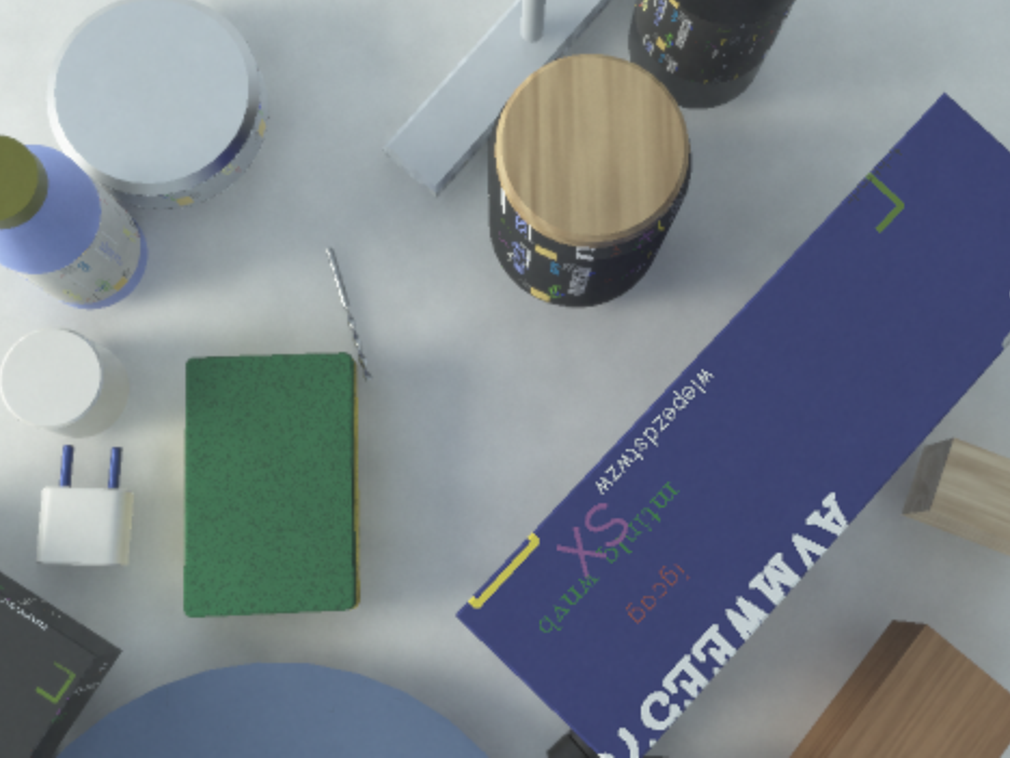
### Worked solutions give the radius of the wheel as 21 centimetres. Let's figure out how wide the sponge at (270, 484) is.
6.6 centimetres.

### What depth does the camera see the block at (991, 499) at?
65.9 centimetres.

